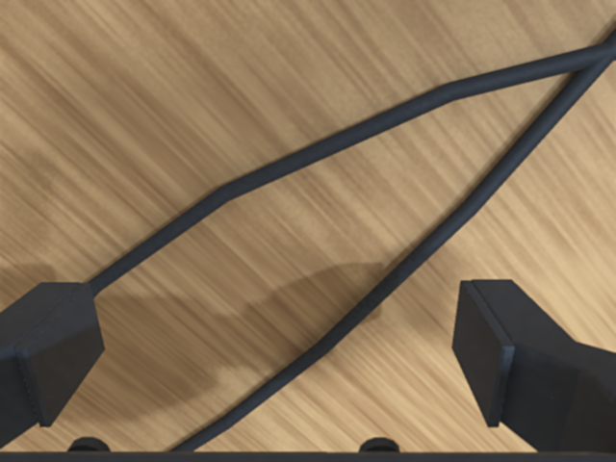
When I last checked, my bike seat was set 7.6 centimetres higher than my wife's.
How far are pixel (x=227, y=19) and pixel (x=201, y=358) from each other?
approx. 10.5 centimetres
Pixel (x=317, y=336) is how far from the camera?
approx. 14.3 centimetres
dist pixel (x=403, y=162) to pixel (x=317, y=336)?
approx. 6.2 centimetres
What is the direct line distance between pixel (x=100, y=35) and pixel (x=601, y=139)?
approx. 13.2 centimetres
